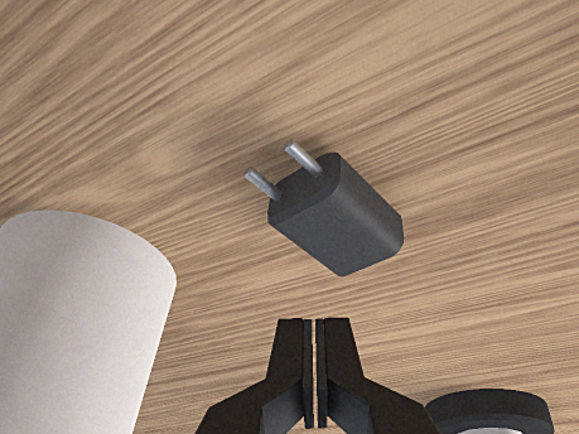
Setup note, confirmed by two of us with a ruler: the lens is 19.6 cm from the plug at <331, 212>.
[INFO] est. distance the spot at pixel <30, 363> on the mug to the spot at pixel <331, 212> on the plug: 15.2 cm
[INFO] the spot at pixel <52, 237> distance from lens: 24.6 cm
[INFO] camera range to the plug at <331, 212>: 19.6 cm
